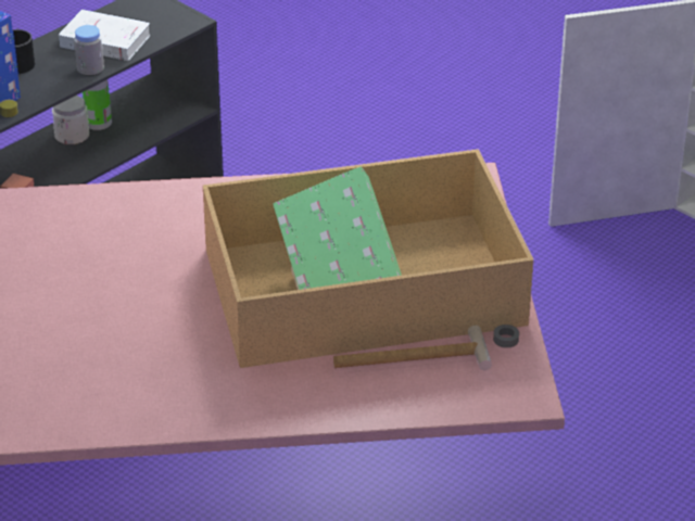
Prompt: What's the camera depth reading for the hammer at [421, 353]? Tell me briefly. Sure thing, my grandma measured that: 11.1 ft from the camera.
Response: The camera sees the hammer at [421, 353] at a depth of 11.1 ft.

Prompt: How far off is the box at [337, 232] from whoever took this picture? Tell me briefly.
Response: The range from the camera to the box at [337, 232] is 11.3 ft.

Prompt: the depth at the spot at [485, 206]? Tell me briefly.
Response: The z-distance from the camera to the spot at [485, 206] is 11.9 ft.

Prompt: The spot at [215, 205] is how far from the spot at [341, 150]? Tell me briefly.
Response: A string stretched from the spot at [341, 150] to the spot at [215, 205] would measure 5 ft.

